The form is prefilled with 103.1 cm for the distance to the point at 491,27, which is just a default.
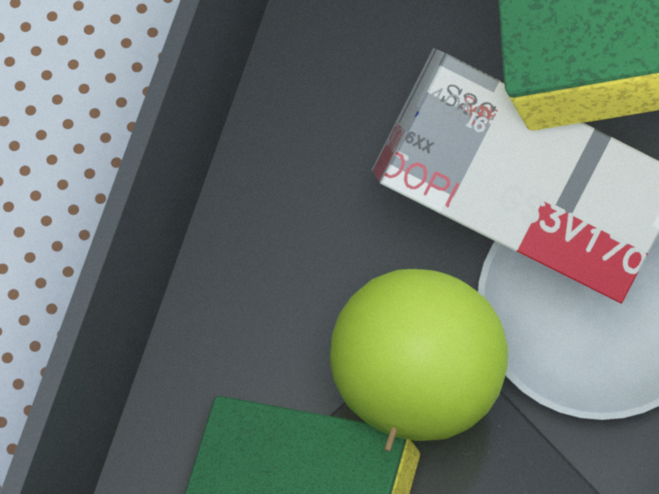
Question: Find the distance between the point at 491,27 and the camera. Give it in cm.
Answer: It's roughly 123 cm from the lens.

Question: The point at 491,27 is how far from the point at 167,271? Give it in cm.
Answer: ~20.3 cm

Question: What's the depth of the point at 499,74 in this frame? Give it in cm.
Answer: 122.2 cm, roughly.

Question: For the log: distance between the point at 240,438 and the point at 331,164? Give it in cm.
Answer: I'd say 15.4 cm.

